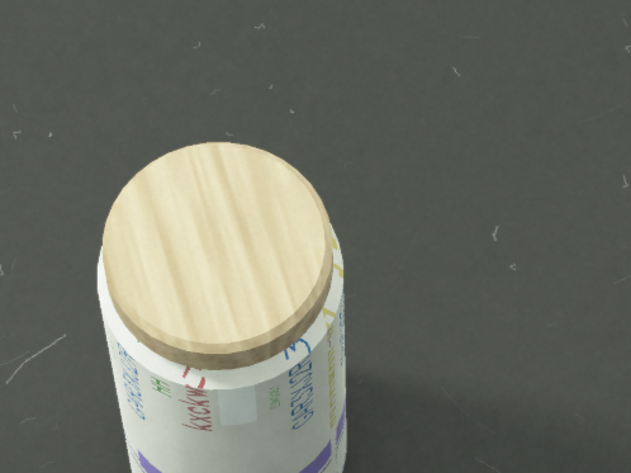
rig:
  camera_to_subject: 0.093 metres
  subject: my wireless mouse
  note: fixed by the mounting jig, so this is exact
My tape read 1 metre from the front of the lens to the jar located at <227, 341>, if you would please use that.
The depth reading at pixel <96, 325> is 1.194 metres.
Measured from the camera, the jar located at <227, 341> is 1 metre away.
